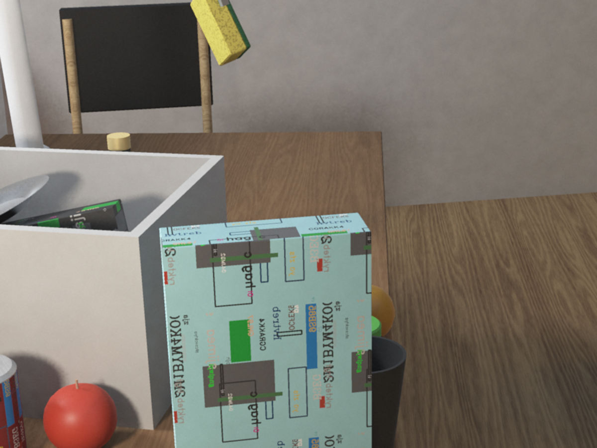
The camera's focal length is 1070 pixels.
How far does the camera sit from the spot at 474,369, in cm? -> 272.2 centimeters.
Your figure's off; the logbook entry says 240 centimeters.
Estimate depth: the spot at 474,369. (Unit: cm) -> 240 centimeters.
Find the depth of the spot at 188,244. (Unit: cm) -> 79 centimeters.
